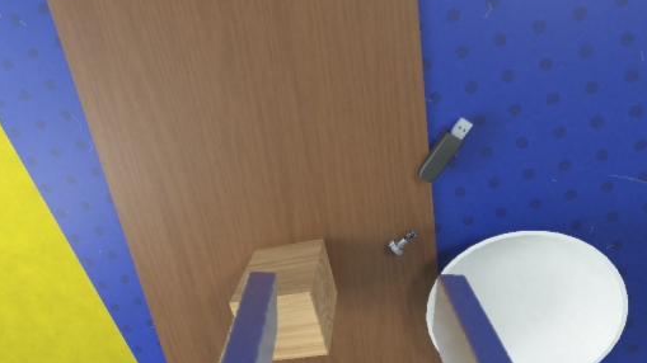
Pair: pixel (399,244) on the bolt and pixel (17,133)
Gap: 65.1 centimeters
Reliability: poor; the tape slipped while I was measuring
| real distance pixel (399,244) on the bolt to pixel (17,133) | 30.1 centimeters |
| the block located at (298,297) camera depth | 27.5 centimeters |
